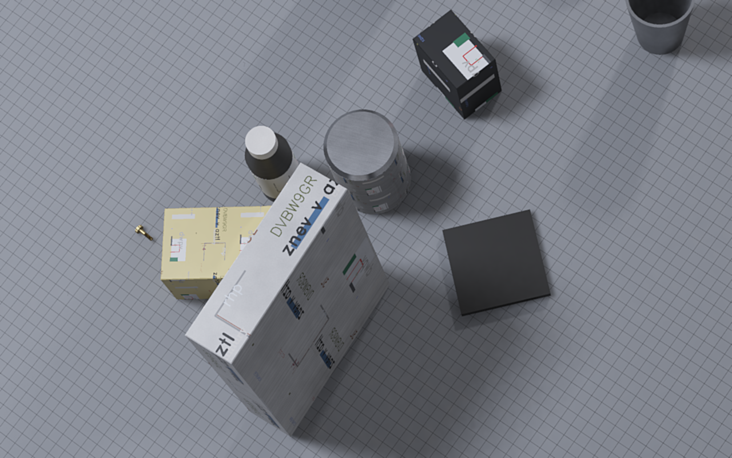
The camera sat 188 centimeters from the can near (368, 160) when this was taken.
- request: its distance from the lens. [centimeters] 188 centimeters
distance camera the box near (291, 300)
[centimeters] 171 centimeters
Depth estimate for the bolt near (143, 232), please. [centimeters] 200 centimeters
